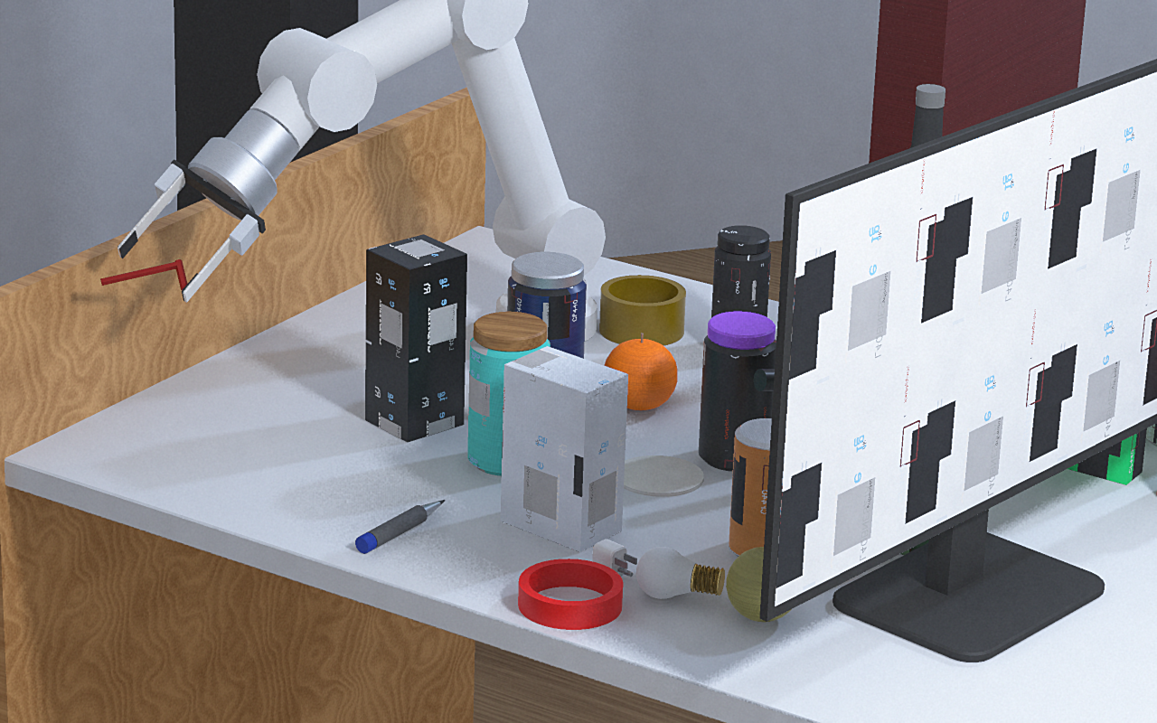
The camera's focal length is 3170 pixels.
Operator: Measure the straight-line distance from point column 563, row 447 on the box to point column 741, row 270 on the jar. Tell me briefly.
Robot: Around 0.5m, point to point.
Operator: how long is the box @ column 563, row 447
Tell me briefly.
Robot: 0.18m end to end.
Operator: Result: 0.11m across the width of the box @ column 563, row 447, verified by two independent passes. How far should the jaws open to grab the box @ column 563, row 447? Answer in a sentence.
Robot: That's given as 0.11m.
